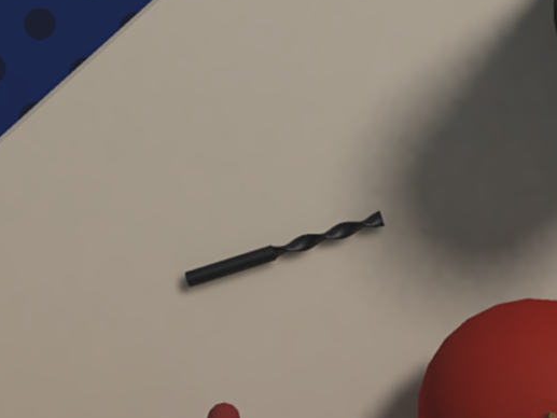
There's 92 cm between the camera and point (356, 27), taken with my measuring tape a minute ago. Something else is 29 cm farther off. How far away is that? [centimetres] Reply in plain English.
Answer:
It works out to 121 cm.
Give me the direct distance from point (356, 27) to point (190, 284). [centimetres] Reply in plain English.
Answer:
A straight line from point (356, 27) to point (190, 284) would be 14.7 cm long.
